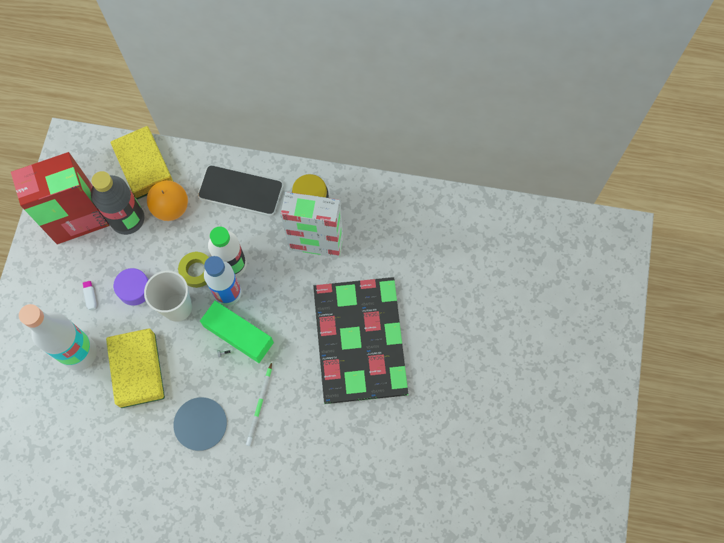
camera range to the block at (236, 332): 1.5 m
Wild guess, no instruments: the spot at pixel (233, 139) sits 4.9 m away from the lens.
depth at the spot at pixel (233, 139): 2.3 m
